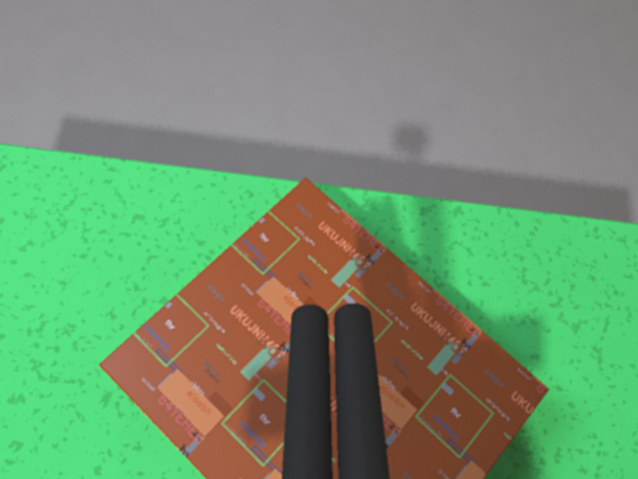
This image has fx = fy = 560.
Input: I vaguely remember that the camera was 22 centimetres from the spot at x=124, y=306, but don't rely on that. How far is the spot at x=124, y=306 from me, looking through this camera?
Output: 26.8 centimetres
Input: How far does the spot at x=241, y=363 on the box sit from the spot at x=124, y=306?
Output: 8.1 centimetres
